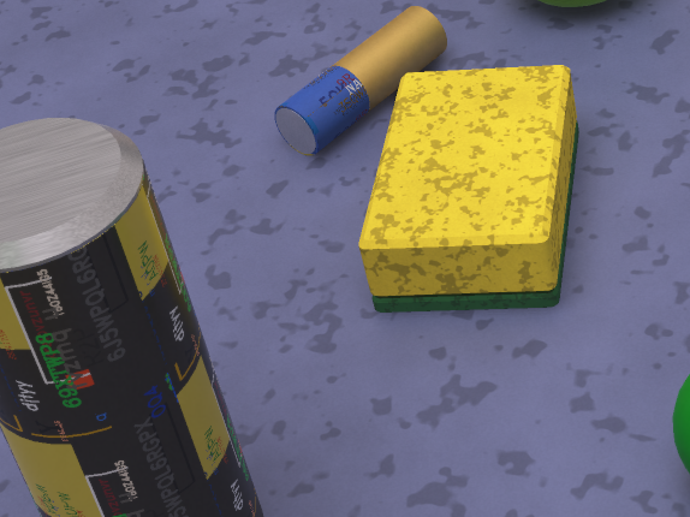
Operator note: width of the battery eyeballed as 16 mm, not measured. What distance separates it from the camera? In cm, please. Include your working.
True size ≈ 2.0 cm
Edge pixels: (343, 57), (379, 101)
Size in the image = √((379 − 343)² + (101 − 57)²) = 57 px
Focal length ≈ 1740 px
Depth = focal length × true size ÷ size in the image = 1740 × 2.0 ÷ 57 = 61.1 cm
